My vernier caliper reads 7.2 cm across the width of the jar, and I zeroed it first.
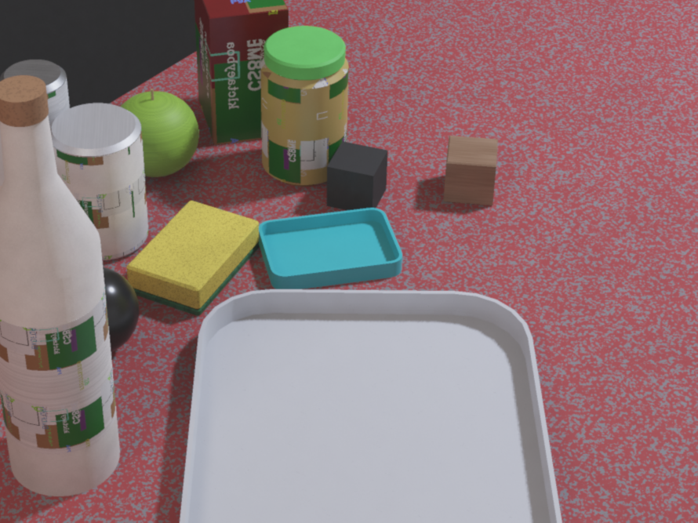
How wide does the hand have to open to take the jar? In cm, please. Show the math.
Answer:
Actual span = 7.2 cm (given)
There's nothing to calculate: the width is 7.2 cm.
